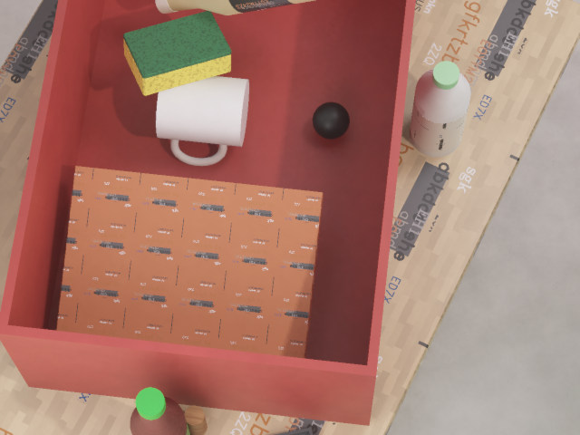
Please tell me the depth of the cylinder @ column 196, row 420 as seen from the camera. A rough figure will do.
1.9 m.

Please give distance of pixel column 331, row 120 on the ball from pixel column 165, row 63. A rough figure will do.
0.2 m.

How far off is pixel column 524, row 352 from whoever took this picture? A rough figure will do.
2.8 m.

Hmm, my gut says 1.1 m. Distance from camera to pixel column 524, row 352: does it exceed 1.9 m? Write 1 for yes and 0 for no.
1

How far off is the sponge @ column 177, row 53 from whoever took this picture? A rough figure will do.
2 m.

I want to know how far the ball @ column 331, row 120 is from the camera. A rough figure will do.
2.1 m.

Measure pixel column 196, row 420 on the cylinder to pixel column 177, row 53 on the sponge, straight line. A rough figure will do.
0.4 m.

